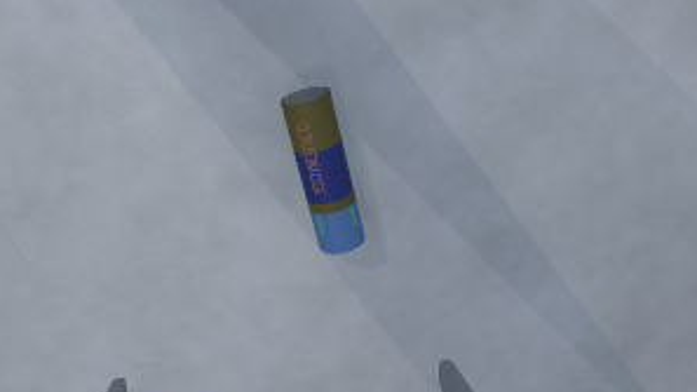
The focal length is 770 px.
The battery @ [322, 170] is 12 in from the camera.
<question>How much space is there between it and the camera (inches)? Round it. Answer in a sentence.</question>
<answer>The camera is 12 in from the battery @ [322, 170].</answer>
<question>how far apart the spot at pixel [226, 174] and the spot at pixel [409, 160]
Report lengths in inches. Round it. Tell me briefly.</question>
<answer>Straight line: 3 in.</answer>
